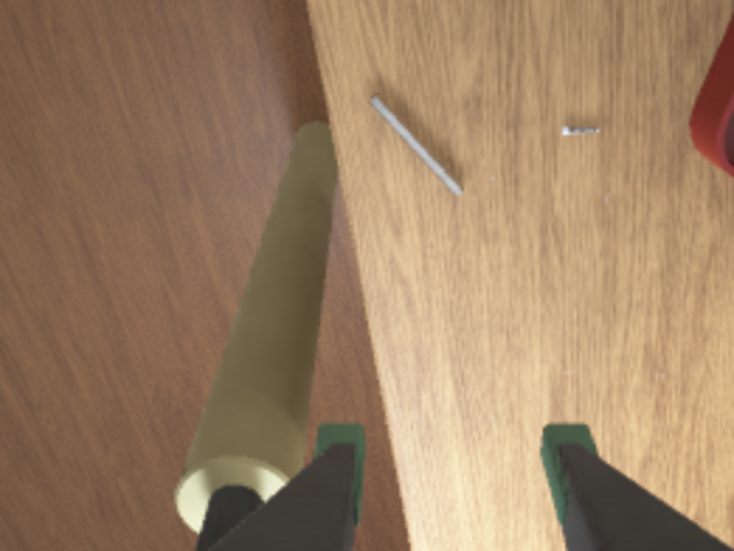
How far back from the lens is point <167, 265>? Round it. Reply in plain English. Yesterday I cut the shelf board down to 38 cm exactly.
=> Roughly 143 cm from the viewpoint.
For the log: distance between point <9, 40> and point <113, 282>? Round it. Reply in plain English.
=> About 49 cm.
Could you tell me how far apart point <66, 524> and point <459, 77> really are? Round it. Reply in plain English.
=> About 179 cm.
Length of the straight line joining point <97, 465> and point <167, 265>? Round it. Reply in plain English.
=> Approximately 60 cm.
